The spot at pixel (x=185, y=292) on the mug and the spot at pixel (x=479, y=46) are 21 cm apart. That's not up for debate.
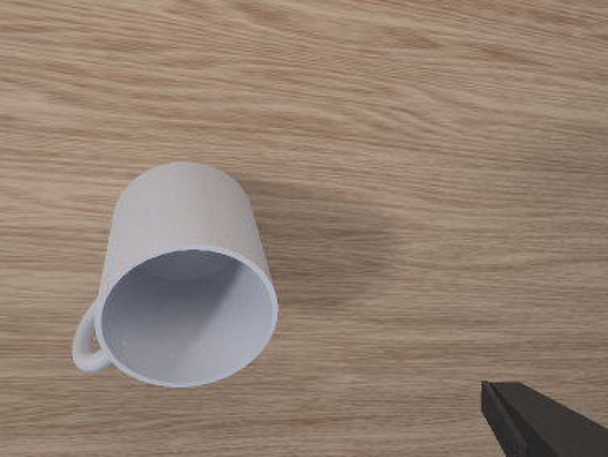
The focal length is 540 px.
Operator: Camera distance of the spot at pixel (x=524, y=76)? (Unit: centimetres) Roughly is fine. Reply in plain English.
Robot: The depth is 30 cm.
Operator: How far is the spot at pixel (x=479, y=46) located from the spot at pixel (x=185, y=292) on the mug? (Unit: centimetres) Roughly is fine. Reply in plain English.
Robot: Using the given value, 21 cm.
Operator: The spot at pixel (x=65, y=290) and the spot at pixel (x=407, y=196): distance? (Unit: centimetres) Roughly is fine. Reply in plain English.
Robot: Straight line: 20 cm.
